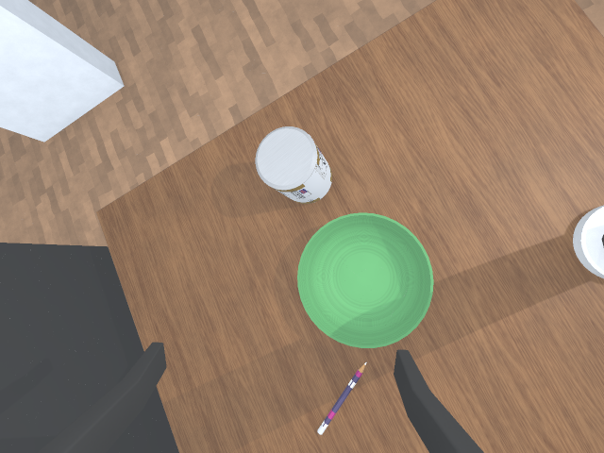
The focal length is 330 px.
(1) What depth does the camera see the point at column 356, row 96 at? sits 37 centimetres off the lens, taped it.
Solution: The camera is 37 centimetres from the point at column 356, row 96.
